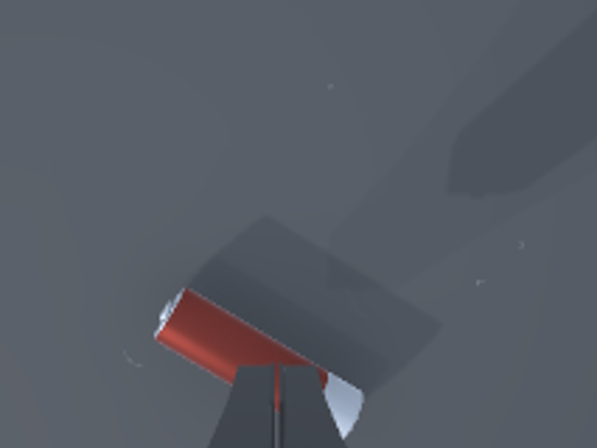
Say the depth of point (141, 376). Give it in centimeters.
Maybe 21 centimeters.
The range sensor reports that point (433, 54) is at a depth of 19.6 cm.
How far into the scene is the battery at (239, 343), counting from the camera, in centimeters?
It's 19.7 centimeters away.
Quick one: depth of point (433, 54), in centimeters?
19.6 centimeters.
